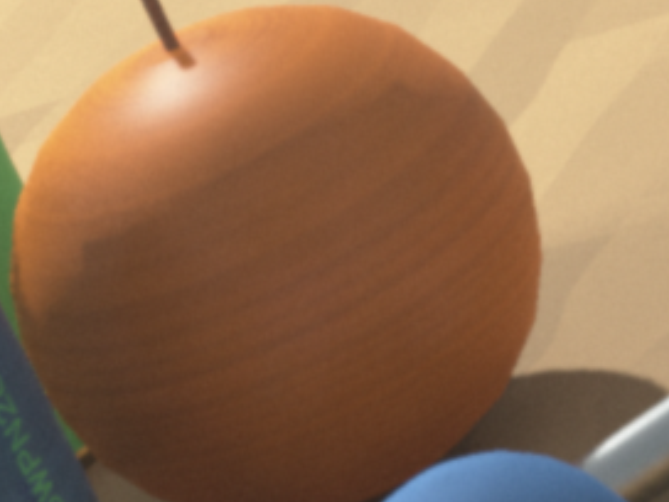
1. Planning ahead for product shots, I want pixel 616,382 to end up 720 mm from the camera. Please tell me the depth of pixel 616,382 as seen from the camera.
About 849 mm
